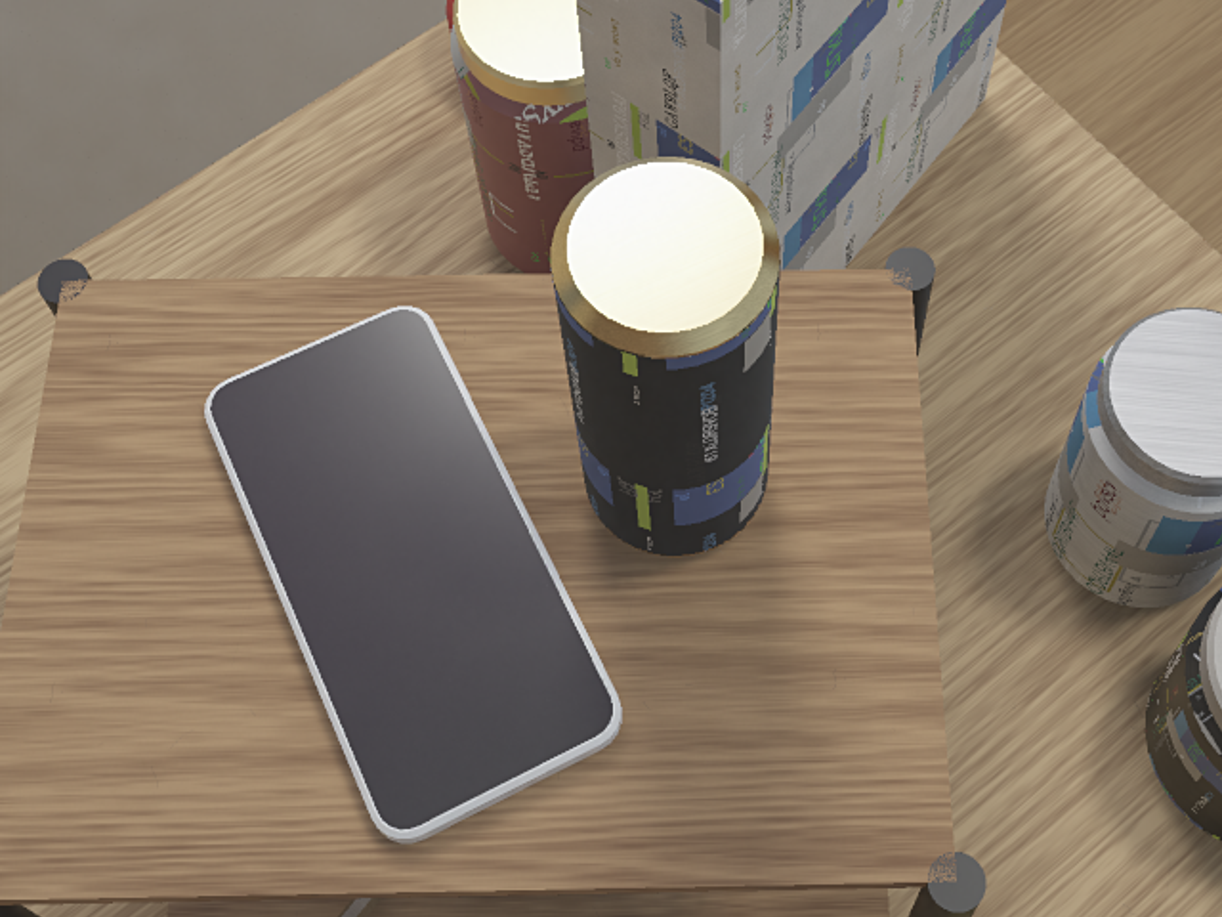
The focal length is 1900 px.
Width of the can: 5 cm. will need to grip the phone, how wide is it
7.1 cm

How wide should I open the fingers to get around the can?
5 cm

